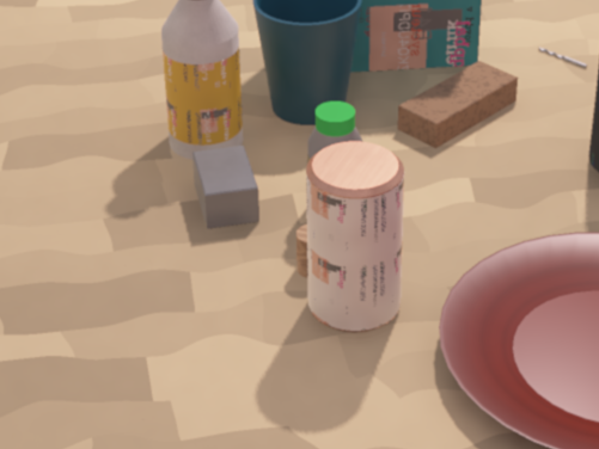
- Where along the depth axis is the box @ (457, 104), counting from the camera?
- 122.3 cm
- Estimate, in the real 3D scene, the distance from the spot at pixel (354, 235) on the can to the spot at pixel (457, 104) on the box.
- 29.2 cm
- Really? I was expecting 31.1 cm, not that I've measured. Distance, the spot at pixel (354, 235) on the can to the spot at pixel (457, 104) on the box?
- 29.2 cm
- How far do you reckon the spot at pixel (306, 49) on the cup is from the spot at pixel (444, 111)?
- 12.8 cm
